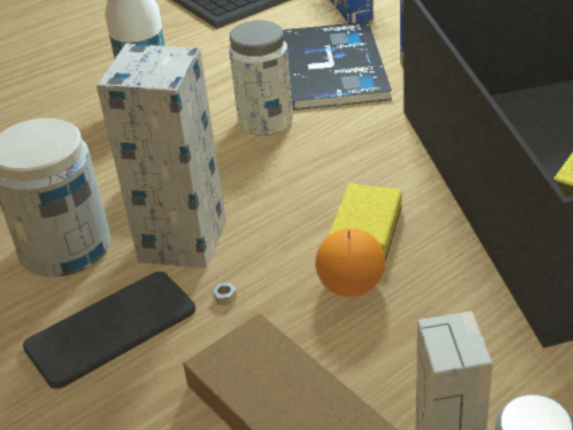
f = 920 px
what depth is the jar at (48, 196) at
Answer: 83.6 cm.
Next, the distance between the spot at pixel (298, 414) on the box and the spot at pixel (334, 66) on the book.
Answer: 56 cm.
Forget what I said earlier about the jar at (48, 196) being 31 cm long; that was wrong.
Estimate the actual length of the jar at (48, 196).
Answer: 15.3 cm.
